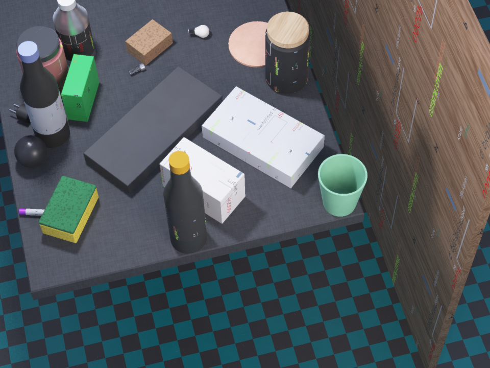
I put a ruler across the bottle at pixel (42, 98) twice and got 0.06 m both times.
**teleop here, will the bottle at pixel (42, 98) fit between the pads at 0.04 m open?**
no

